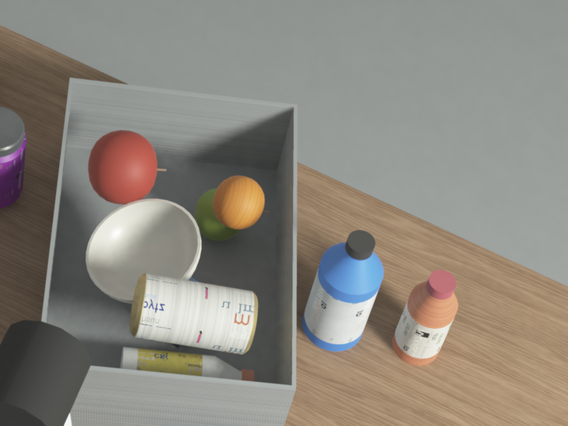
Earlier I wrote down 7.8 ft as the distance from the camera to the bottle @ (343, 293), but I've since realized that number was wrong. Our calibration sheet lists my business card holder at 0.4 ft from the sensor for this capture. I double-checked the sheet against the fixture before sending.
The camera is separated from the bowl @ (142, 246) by 6 ft.
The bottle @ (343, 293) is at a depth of 5.8 ft.
